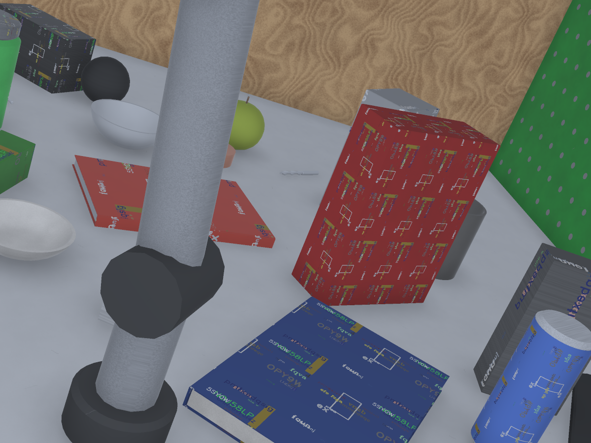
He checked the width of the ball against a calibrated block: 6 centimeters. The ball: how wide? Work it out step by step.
True size ≈ 6.0 cm, as given
There's nothing to calculate: the width is 6.0 cm.
